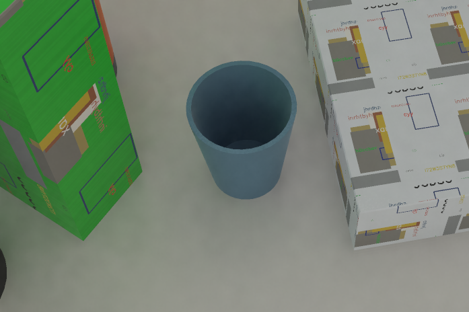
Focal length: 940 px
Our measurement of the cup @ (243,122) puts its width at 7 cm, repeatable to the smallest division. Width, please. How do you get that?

Real span ≈ 7.0 cm (as stated)
Answer: 7.0 cm
